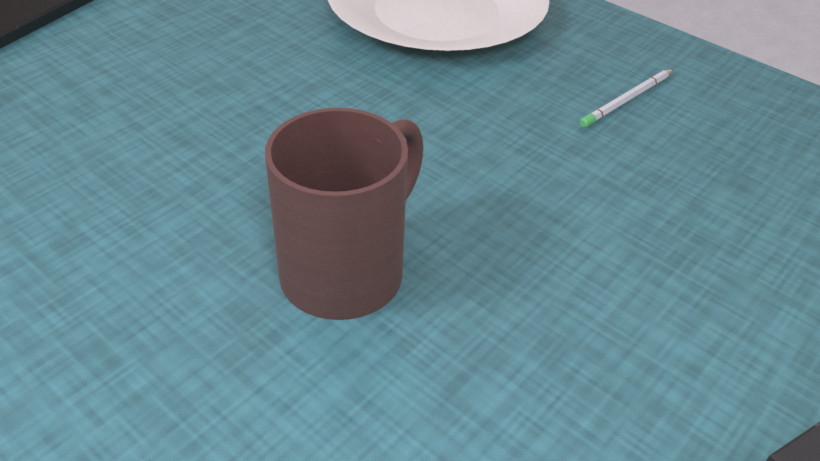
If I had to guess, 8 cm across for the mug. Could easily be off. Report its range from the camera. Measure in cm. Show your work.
Physical size: about 7.2 cm
Endpoints: (270, 202), (404, 224)
Apparent size = sqrt((404 - 270)^2 + (224 - 202)^2) = 136 px
Focal length: about 800 px
Depth = focal length * physical size / apparent size = 800 * 7.2 / 136 = 42.4 cm
